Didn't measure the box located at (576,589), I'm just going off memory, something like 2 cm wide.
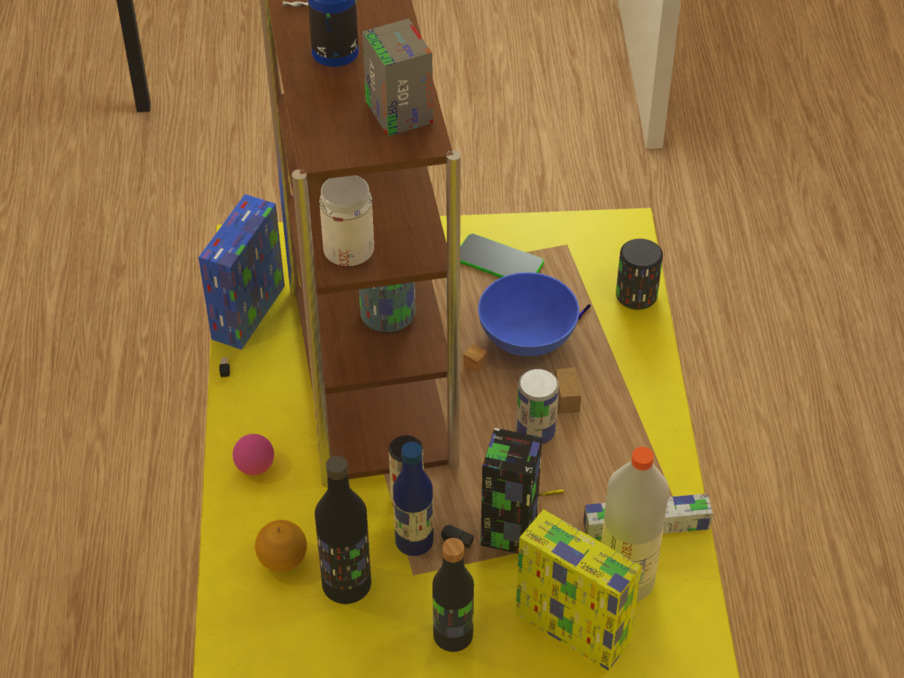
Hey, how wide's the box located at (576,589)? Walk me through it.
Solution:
Distance from the camera ≈ 247.7 cm
Edges: (518, 554), (633, 623)
Apparent size = √((633 - 518)² + (623 - 554)²) = 134 px
Focal length ≈ 1710 px
True size = distance from the camera × apparent size / focal length = 247.7 × 134 / 1710 = 19.4 cm
